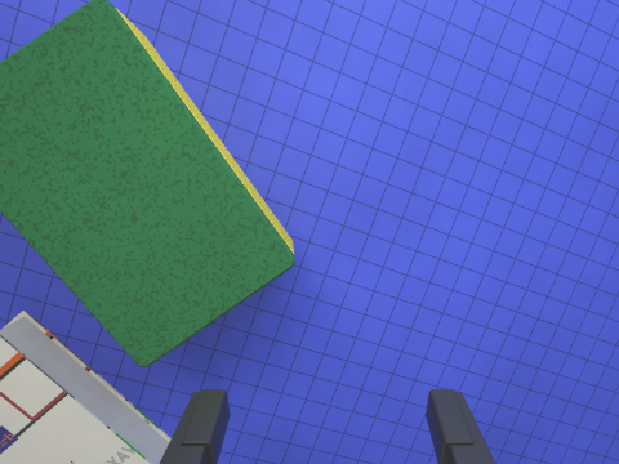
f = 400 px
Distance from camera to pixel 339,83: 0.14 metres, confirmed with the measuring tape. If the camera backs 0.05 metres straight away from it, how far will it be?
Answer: 0.19 metres
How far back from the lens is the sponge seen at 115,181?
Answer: 0.11 metres
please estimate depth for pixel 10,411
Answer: 0.13 metres
